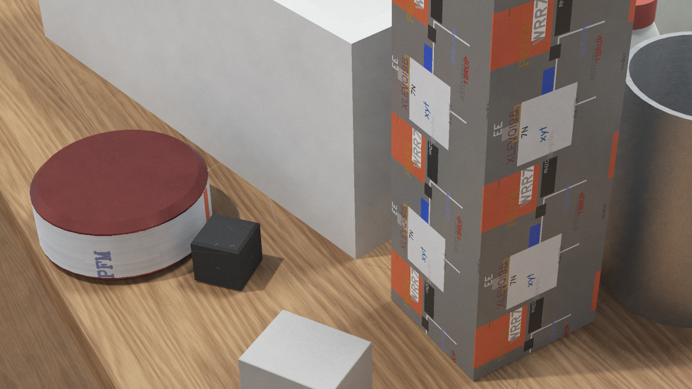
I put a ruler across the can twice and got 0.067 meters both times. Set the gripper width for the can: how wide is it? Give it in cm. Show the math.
Physical size = 6.7 cm (your figure)
So the width is 6.7 cm.
